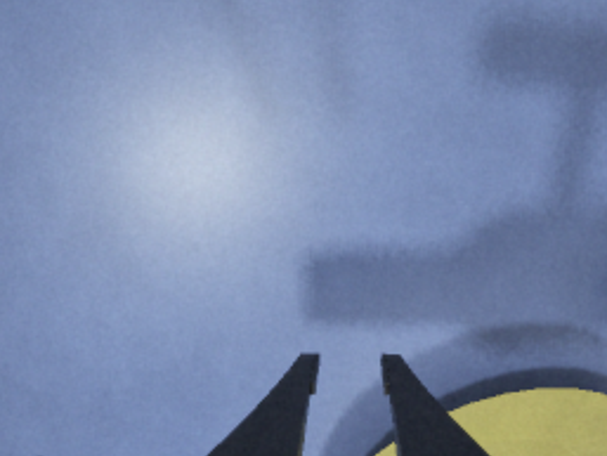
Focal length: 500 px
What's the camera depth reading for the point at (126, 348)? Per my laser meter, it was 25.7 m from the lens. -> It looks closer to 25.7 cm, so I'd double-check that 25.7 m.
